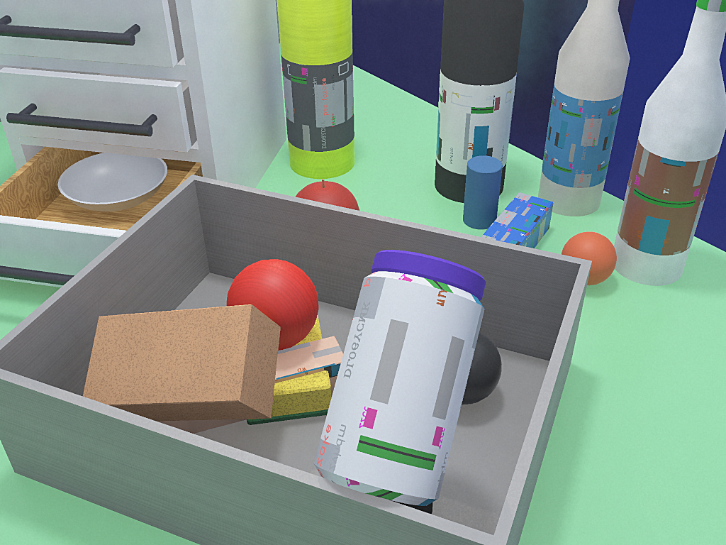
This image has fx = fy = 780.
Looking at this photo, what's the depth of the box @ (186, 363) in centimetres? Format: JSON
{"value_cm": 58.7}
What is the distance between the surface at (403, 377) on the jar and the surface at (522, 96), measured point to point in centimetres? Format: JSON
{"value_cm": 139.4}
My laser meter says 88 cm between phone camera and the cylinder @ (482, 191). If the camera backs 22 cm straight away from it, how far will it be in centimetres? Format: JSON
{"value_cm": 110}
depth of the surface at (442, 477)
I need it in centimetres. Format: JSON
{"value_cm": 49.1}
